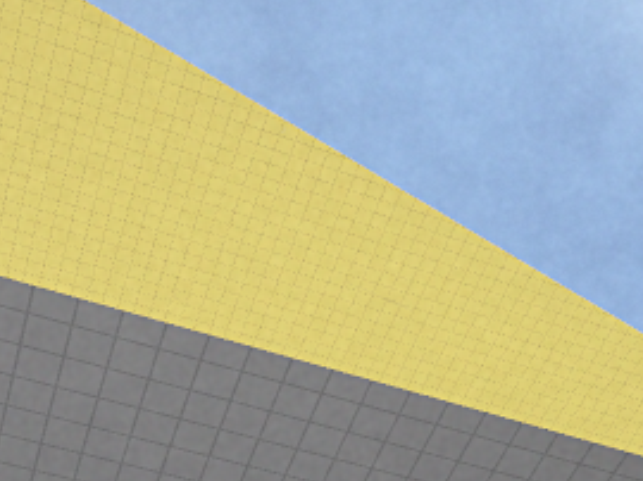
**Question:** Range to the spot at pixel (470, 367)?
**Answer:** That's 56.5cm.

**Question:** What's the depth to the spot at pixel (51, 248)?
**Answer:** The depth is 53.8cm.

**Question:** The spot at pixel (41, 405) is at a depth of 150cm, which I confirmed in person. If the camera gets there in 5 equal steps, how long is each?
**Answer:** That would be 30cm.

